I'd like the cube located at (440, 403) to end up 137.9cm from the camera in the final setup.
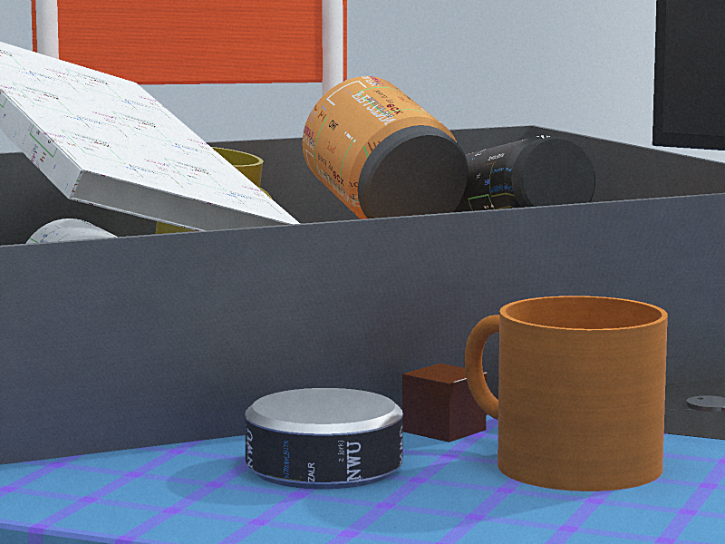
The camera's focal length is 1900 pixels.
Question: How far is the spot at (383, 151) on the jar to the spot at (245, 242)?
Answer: Roughly 24.9cm

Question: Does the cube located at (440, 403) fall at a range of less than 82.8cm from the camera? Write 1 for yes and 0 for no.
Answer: 0

